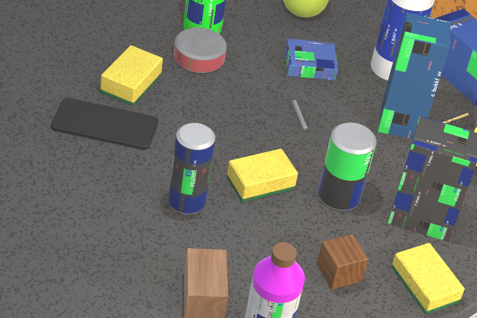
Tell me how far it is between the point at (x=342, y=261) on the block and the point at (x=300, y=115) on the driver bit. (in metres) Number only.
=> 0.3
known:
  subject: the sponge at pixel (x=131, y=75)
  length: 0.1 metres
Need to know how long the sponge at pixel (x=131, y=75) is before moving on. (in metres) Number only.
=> 0.1
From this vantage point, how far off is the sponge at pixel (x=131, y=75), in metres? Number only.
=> 1.8
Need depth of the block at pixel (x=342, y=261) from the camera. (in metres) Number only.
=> 1.6
